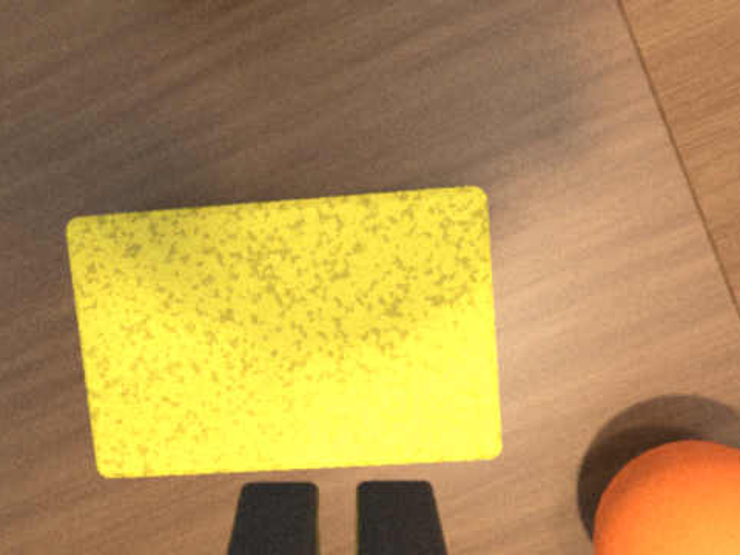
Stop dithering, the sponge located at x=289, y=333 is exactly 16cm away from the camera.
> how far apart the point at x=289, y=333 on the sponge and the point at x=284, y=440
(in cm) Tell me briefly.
I get 2.5 cm.
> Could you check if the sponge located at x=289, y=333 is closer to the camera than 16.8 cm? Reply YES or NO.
YES
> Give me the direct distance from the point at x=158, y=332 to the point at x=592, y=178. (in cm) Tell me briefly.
I get 11.1 cm.
